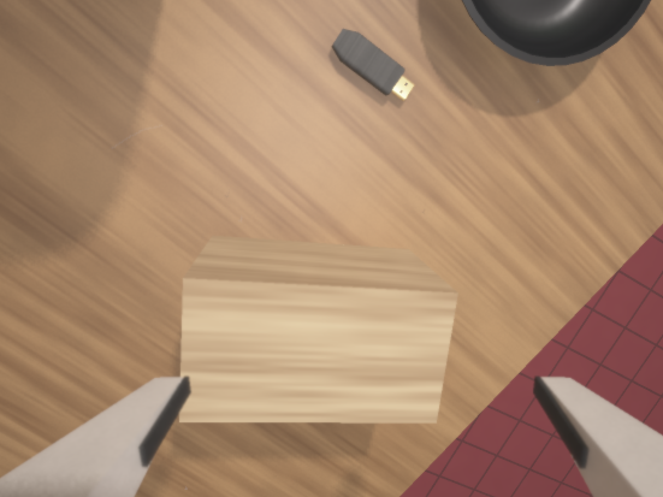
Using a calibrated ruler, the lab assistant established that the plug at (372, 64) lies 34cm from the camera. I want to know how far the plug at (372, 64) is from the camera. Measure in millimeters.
340 millimetres.
